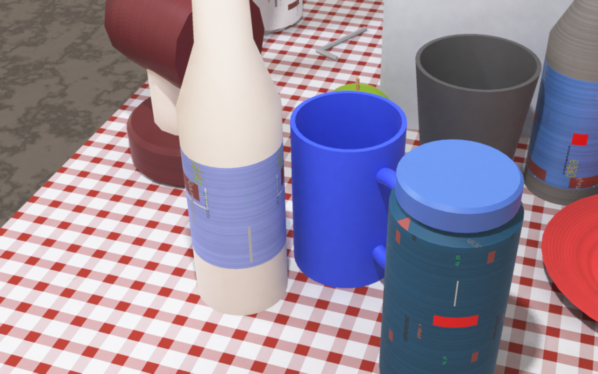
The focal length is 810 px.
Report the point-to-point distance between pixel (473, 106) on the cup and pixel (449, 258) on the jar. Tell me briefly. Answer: approx 17.6 centimeters
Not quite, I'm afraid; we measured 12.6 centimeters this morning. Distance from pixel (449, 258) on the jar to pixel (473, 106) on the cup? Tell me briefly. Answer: Straight line: 12.6 centimeters.
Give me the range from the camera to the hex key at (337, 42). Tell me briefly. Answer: The camera is 58.5 centimeters from the hex key at (337, 42).
